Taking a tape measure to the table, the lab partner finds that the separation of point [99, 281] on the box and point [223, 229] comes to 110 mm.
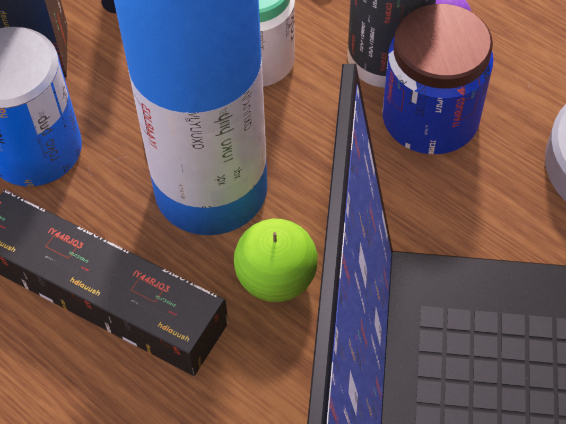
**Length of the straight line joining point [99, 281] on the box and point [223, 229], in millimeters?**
110 mm.

